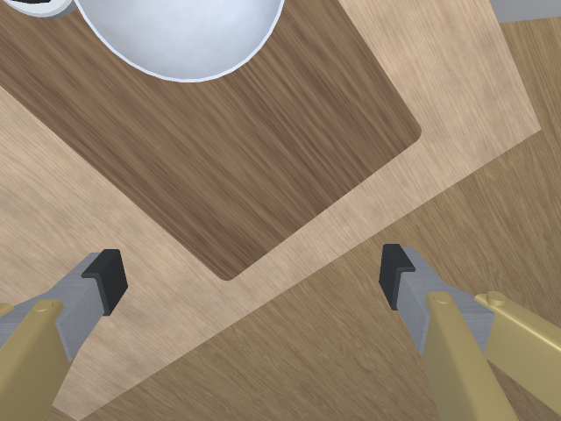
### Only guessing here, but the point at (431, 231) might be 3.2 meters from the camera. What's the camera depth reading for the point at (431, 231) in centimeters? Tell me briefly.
About 156.3 cm from the camera.

